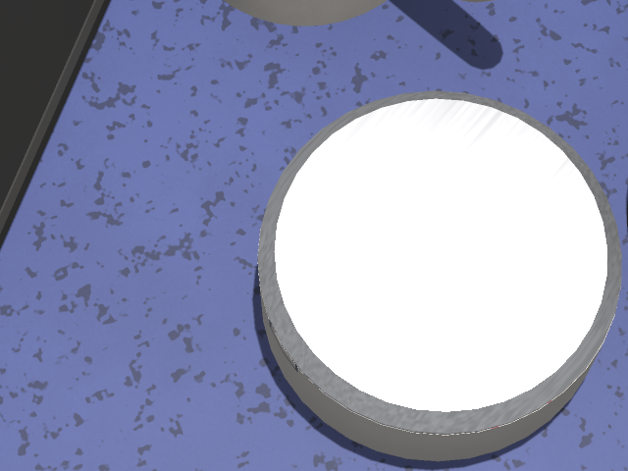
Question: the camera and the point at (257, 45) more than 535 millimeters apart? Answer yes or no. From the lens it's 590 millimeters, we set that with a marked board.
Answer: yes

